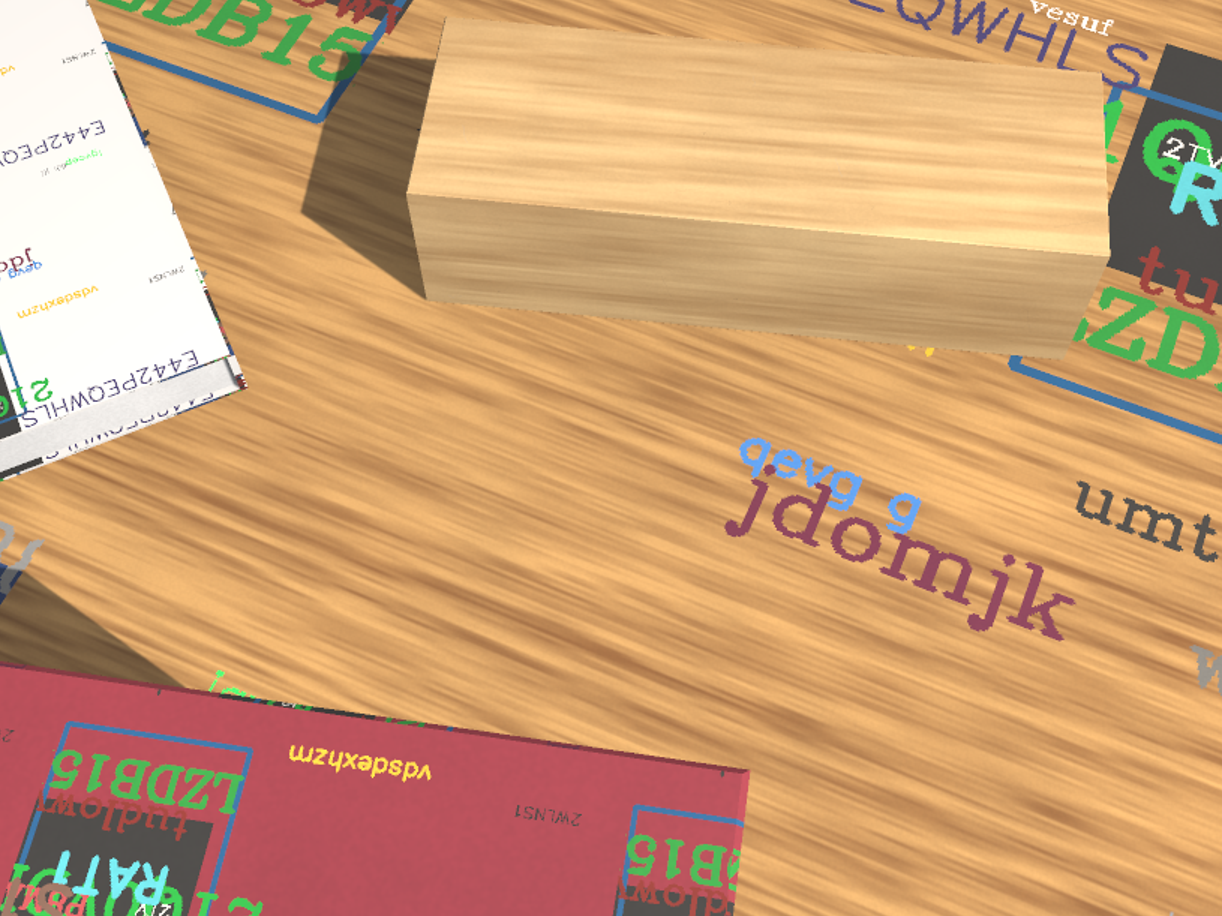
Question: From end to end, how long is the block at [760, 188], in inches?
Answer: 6.5 inches

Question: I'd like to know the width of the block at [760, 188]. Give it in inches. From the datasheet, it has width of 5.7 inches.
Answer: 5.7 inches

